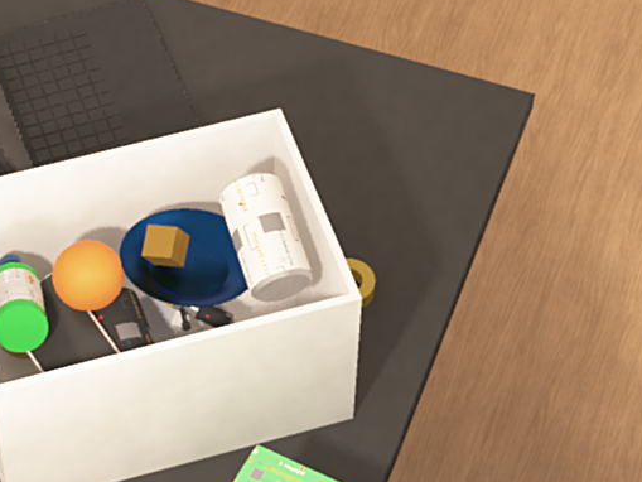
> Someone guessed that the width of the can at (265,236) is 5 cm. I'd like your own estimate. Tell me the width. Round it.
I'd put it at 6 cm.
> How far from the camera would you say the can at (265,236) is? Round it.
The depth is 245 cm.
